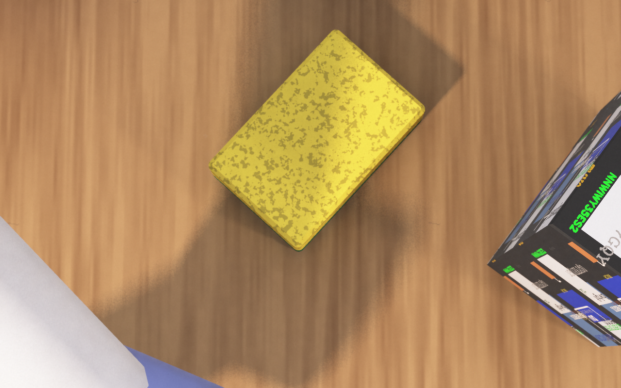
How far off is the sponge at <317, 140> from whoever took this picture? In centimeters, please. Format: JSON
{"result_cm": 58.1}
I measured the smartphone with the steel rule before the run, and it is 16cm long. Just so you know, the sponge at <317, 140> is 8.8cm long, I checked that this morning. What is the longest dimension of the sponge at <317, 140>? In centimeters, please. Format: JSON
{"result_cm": 8.8}
